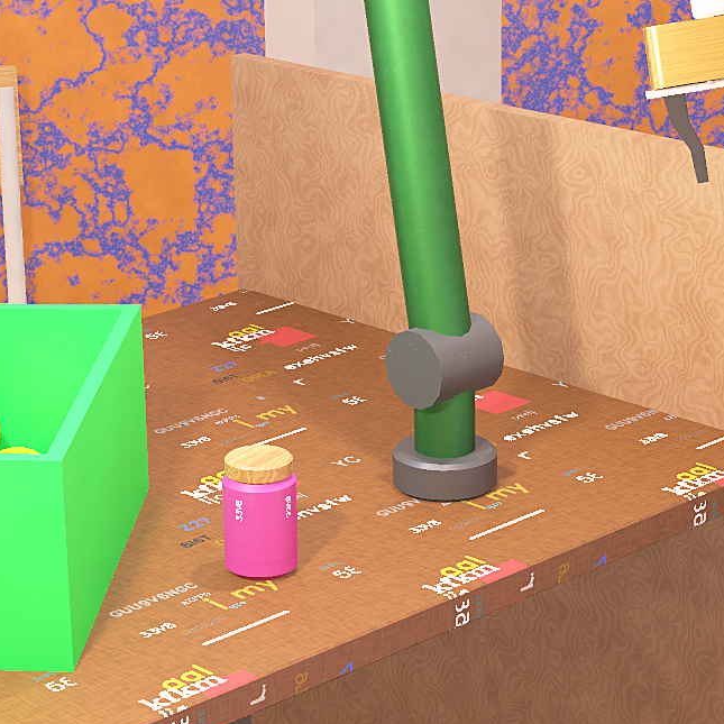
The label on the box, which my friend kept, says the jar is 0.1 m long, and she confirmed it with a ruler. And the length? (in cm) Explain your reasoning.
Actual size = 10.0 cm (your figure)
There's nothing to calculate: the length is 10.0 cm.
